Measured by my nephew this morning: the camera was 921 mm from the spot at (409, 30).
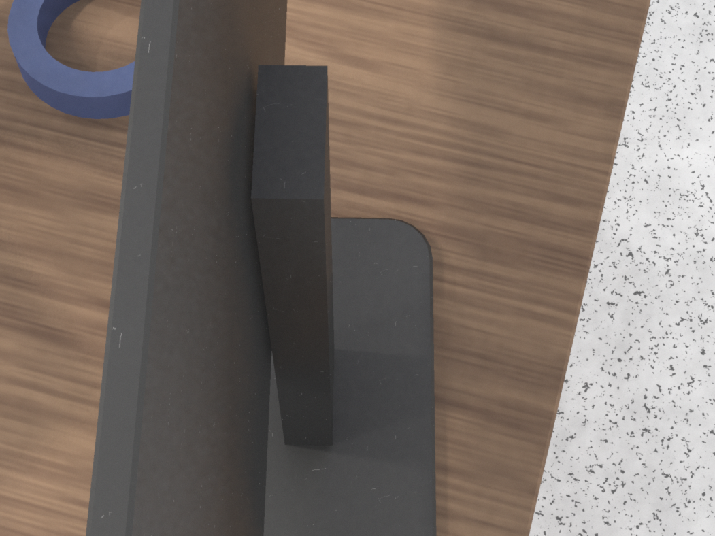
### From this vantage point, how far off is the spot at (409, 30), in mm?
921 mm

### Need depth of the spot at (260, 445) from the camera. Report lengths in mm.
603 mm

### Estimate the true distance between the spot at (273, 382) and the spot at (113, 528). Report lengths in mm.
541 mm

